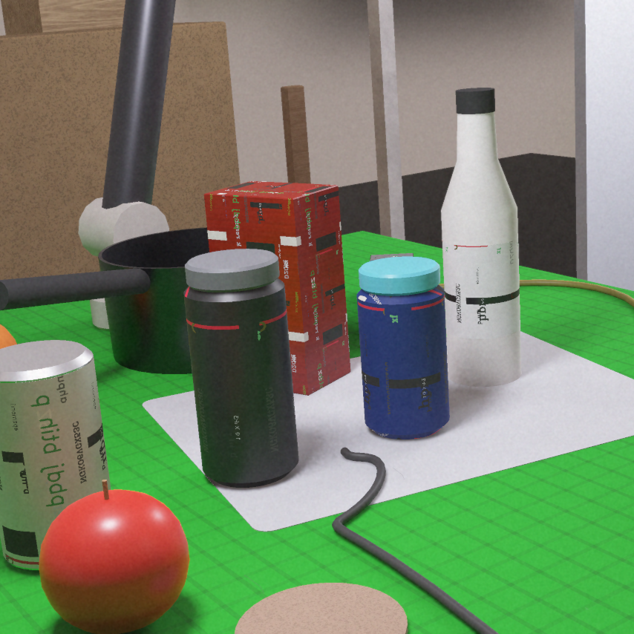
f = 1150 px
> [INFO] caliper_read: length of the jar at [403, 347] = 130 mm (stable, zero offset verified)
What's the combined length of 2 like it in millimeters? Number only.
260
